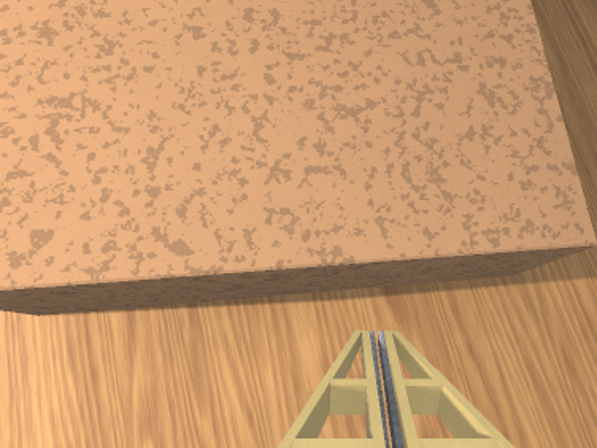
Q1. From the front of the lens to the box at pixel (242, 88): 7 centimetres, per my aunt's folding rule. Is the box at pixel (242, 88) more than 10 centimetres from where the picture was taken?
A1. no

